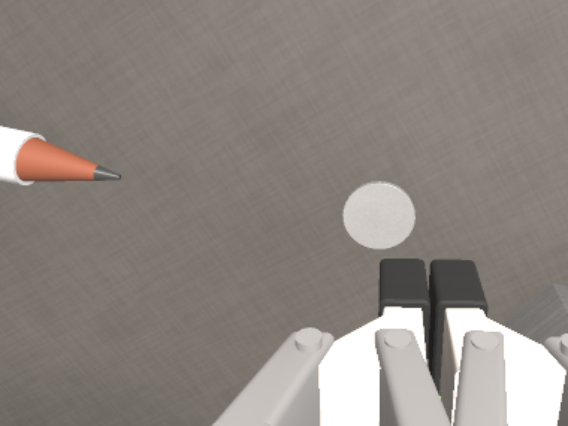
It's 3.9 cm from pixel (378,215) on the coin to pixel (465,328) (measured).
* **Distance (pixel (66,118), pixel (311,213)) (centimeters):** 5.4
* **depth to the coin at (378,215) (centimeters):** 10.9
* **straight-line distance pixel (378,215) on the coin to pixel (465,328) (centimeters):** 3.9
